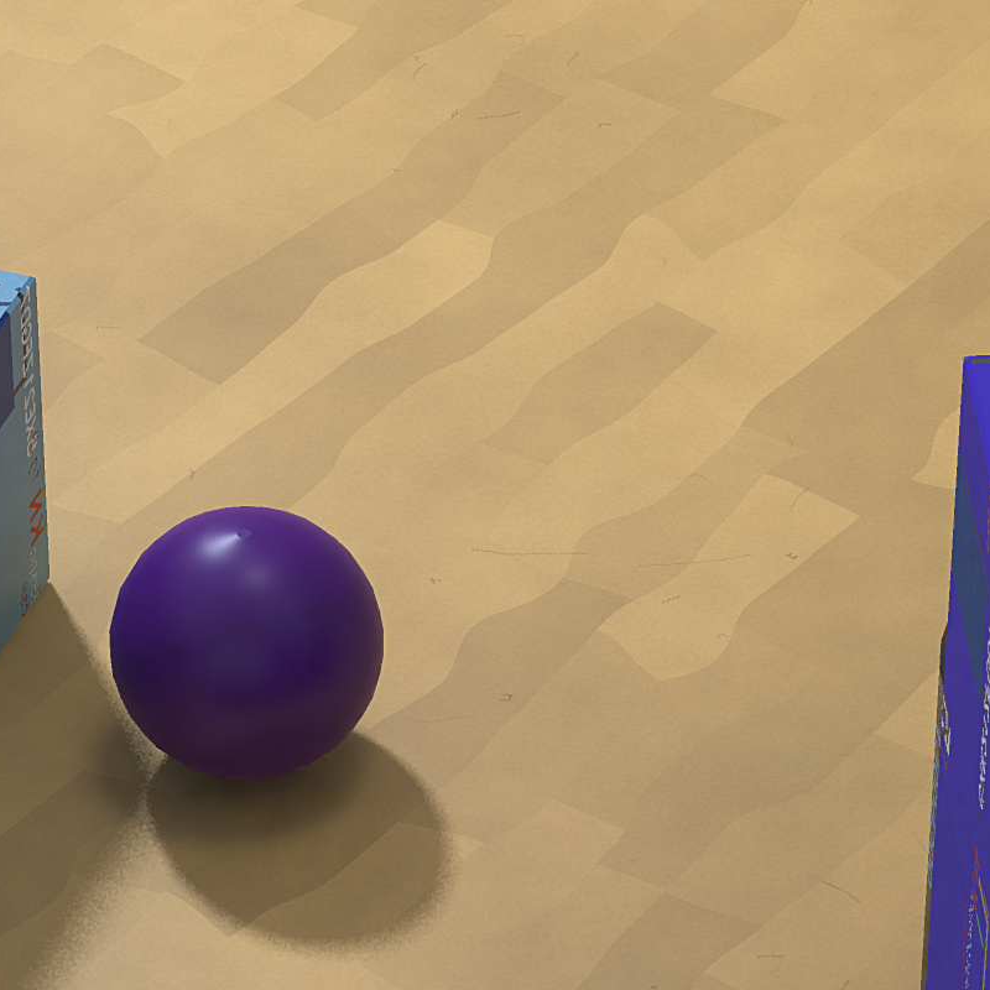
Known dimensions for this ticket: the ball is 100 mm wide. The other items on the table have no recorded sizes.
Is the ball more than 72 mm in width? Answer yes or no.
Yes.
